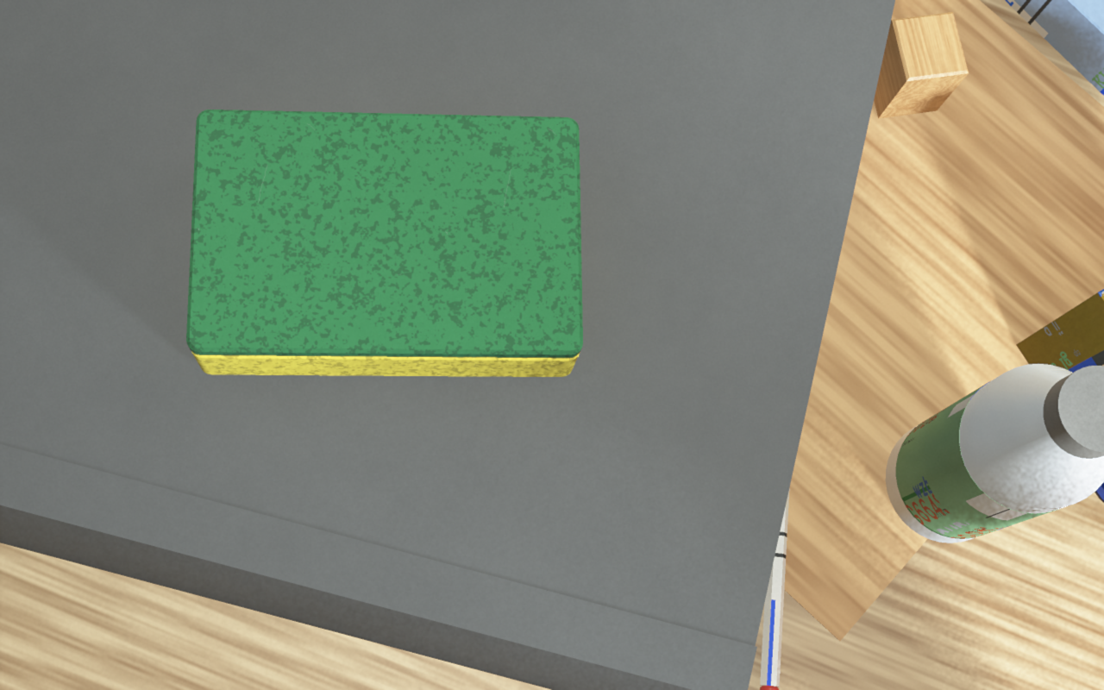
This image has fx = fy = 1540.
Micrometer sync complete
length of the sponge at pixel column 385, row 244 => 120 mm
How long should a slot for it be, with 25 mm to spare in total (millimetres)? 145 mm
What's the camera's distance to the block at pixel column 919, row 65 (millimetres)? 755 mm
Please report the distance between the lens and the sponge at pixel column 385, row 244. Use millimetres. 476 mm
